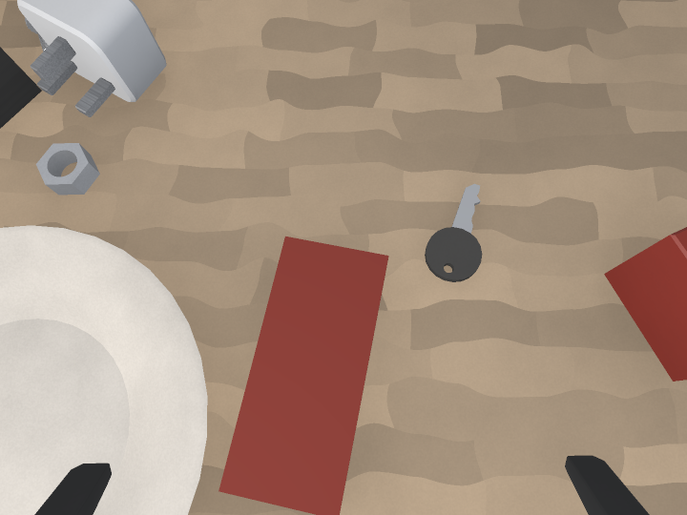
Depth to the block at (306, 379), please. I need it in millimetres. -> 166 millimetres
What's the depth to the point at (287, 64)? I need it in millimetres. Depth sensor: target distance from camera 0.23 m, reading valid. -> 230 millimetres
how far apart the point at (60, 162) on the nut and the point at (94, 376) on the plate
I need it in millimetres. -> 94 millimetres
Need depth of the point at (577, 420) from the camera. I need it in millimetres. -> 178 millimetres
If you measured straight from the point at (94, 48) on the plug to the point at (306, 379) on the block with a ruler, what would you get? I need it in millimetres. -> 148 millimetres
